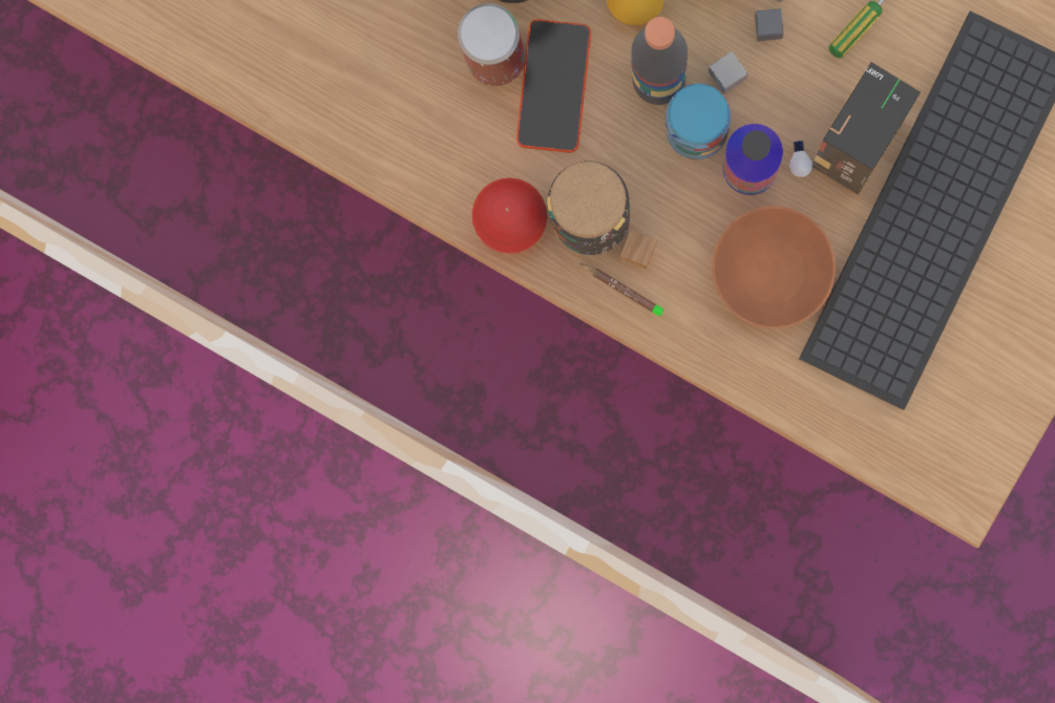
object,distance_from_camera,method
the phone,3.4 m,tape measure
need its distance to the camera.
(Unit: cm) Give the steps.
Distance ≈ 340.0 cm (from the question)
No estimate is needed, so the answer is 340.0 cm.
